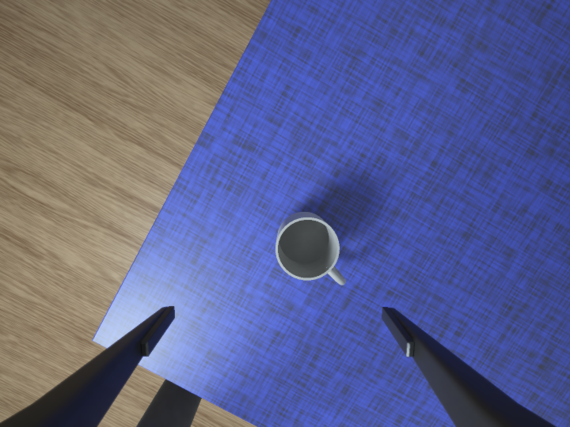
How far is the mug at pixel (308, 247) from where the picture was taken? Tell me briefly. Around 47.4 centimetres.
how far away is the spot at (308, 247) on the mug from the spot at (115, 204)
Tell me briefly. Around 113.7 centimetres, point to point.
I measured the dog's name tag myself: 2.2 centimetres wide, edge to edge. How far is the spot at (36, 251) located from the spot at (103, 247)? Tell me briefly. About 28.7 centimetres apart.
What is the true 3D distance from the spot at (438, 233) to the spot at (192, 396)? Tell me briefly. Around 56 centimetres.
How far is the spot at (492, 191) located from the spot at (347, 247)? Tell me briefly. Straight line: 23.3 centimetres.
